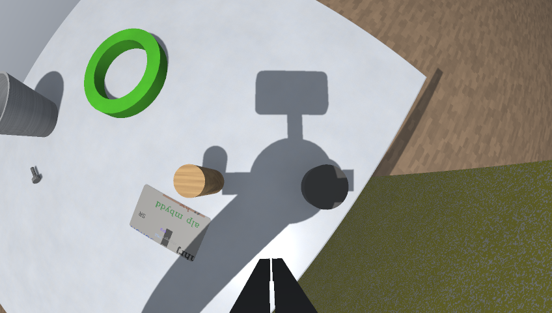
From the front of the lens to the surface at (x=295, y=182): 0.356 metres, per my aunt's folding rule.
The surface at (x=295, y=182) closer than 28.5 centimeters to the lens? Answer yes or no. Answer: no
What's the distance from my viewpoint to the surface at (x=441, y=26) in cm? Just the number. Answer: 134.8
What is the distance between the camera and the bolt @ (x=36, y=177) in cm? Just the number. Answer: 33.4
